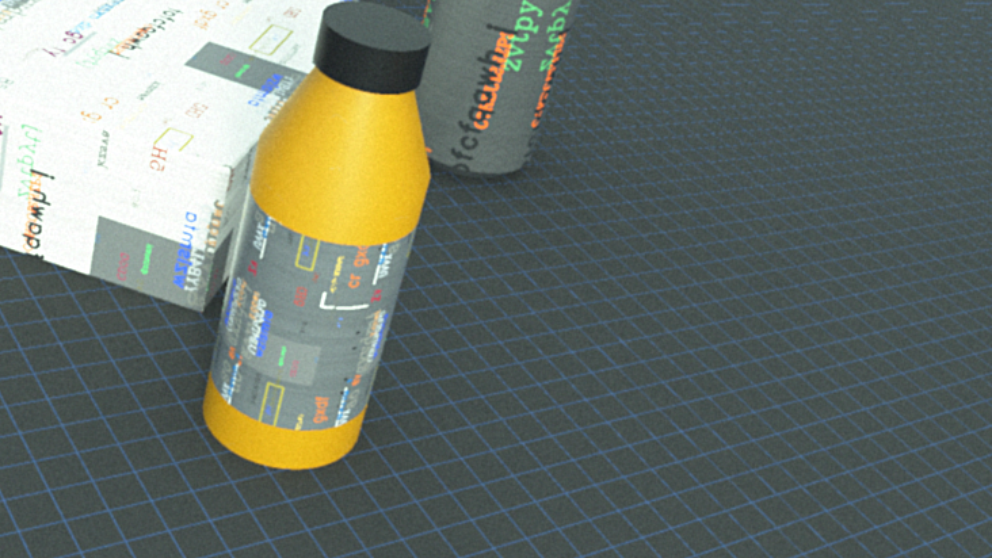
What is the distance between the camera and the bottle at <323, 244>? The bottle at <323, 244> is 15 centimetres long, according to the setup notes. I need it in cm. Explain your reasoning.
True size: about 15.0 cm (your figure)
Edges: (275, 466), (378, 5)
Apparent size = sqrt((378 - 275)^2 + (466 - 5)^2) = 472 px
Focal length: about 1410 px
Depth = focal length * true size / apparent size = 1410 * 15.0 / 472 = 44.8 cm
